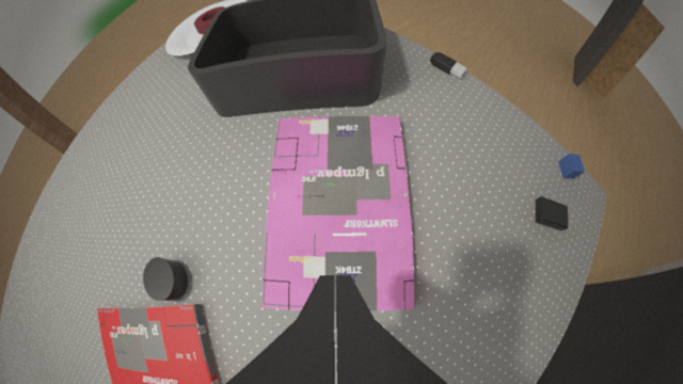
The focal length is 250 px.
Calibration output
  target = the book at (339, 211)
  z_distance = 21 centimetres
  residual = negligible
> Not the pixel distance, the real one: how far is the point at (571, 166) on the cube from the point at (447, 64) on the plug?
20 centimetres
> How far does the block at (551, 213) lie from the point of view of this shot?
20 centimetres
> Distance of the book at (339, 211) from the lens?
21 centimetres
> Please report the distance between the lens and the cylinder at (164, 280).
18 centimetres
